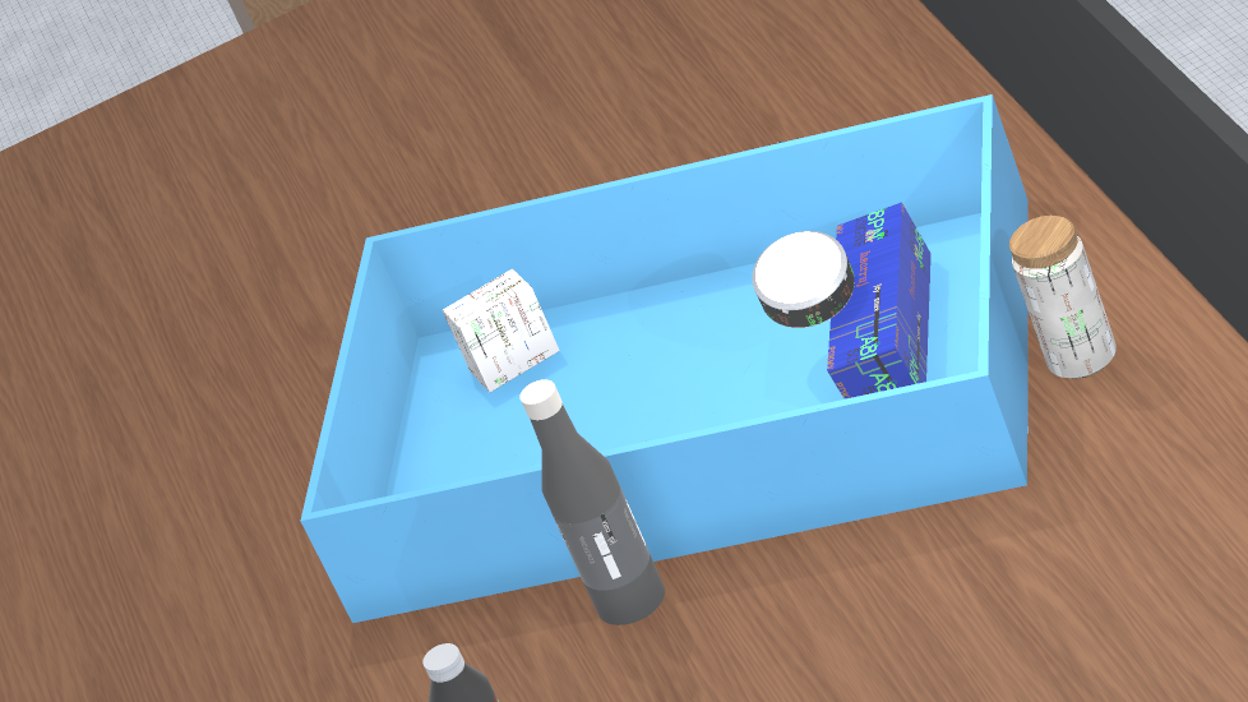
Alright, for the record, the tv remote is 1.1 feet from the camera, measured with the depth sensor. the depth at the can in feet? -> 10.7 feet
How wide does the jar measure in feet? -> 0.2 feet
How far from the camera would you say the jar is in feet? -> 10.3 feet
